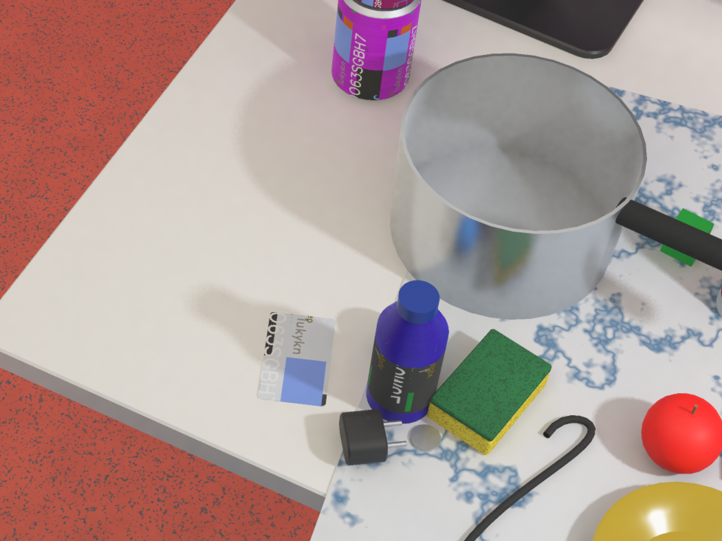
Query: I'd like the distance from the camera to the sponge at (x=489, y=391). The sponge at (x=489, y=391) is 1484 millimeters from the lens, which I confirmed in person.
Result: 1484 millimeters.
